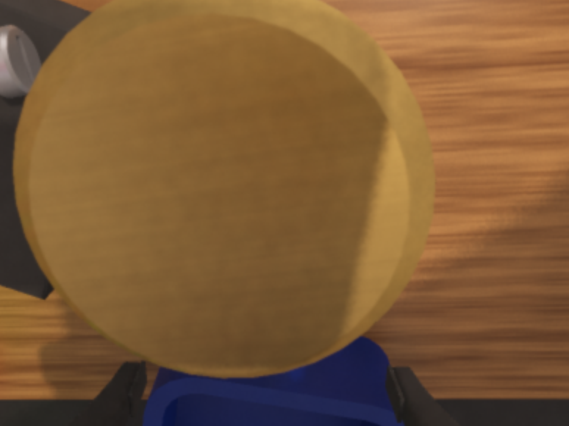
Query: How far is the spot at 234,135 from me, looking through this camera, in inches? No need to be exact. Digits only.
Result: 2
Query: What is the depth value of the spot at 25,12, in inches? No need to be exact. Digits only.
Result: 4
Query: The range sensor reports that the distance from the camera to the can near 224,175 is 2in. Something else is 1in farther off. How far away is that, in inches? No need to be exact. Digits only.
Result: 3
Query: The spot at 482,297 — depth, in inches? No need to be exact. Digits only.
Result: 8
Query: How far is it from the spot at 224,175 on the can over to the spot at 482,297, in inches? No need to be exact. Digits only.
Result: 7
